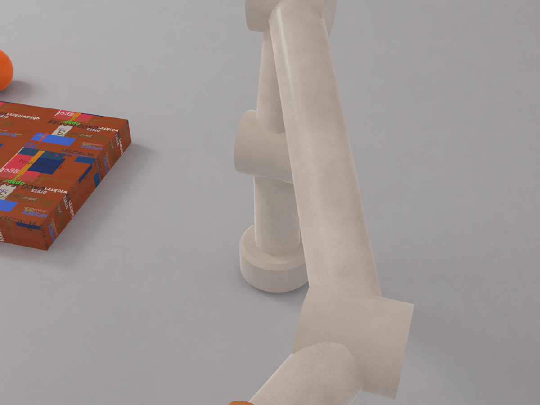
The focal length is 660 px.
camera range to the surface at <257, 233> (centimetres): 57
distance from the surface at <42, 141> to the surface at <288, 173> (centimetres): 34
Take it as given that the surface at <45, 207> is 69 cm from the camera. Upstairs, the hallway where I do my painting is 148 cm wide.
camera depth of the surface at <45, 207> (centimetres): 69
